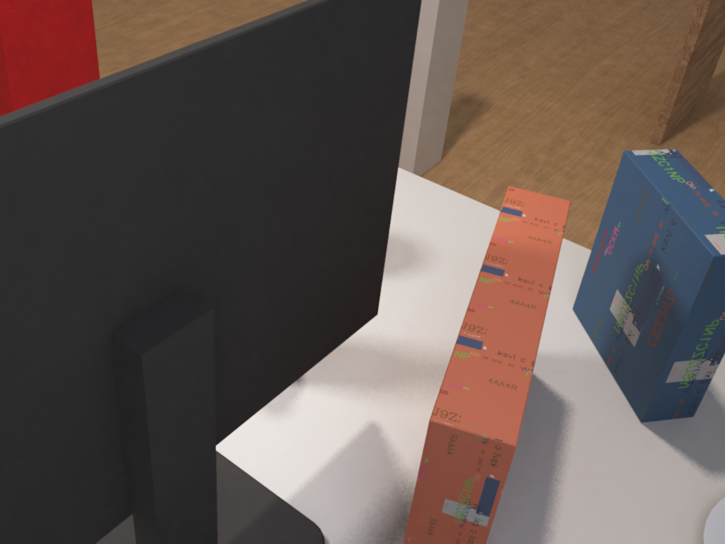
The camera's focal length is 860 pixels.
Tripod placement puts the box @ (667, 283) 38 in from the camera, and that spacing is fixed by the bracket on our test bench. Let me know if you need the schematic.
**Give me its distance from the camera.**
It's 38 in away.

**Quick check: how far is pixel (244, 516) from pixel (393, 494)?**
Straight line: 6.3 in.

